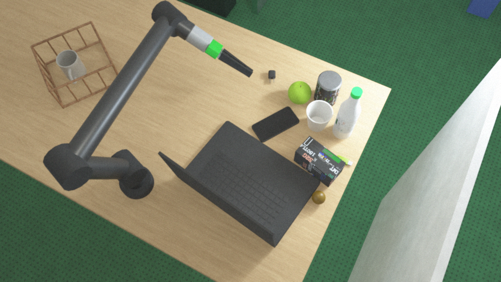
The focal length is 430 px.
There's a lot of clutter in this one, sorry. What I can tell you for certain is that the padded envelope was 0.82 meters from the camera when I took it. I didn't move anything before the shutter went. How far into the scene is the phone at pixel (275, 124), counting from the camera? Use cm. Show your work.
Physical size ≈ 6.7 cm
Edges: (270, 115), (280, 133)
Size in pixels = √((280 - 270)² + (133 - 115)²) = 21 px
Depth = focal length · physical size / size in pixels = 430 · 6.7 / 21 = 137.2 cm
